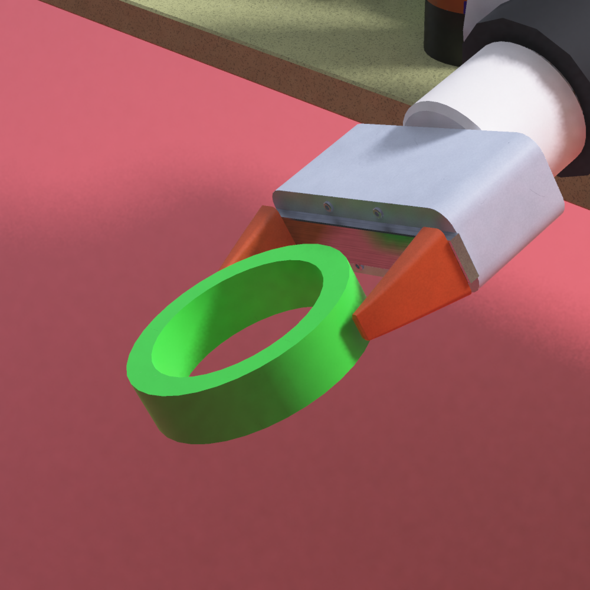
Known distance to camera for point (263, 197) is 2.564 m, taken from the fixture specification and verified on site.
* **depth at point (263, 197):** 2.564 m
